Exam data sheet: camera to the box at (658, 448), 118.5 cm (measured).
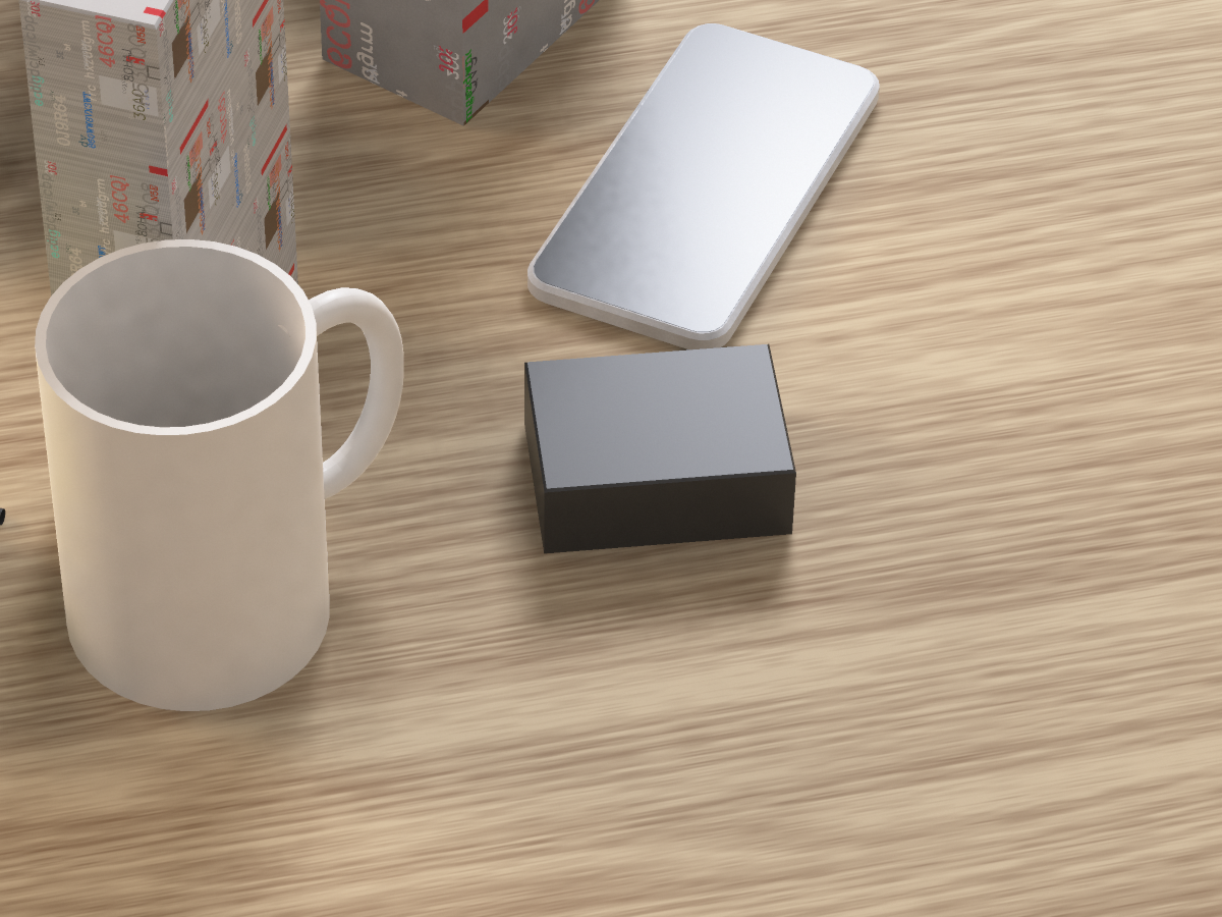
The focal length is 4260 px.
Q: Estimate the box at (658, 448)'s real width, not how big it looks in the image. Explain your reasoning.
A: Distance from the camera ~ 118.5 cm (given)
Edges: (530, 458), (788, 437)
Span in the image = sqrt((788 - 530)**2 + (458 - 437)**2) = 259 px
Physical span = distance from the camera * span in the image / focal length = 118.5 * 259 / 4260 = 7.2 cm
